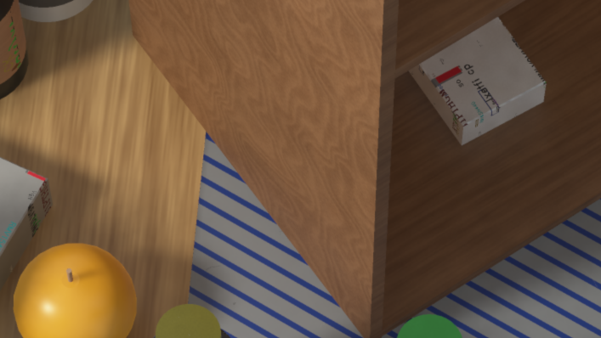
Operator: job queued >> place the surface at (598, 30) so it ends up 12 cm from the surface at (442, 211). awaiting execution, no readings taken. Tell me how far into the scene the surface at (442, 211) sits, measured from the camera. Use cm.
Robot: 140.6 cm.
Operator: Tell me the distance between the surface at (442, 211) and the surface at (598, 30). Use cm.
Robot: 13.6 cm.
